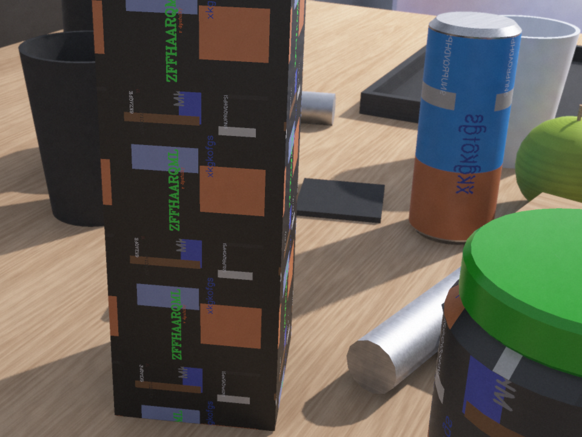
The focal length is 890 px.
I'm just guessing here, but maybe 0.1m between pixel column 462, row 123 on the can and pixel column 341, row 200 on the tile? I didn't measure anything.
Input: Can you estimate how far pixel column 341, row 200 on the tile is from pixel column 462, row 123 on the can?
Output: 0.11m.
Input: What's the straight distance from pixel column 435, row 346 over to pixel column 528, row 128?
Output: 0.29m.
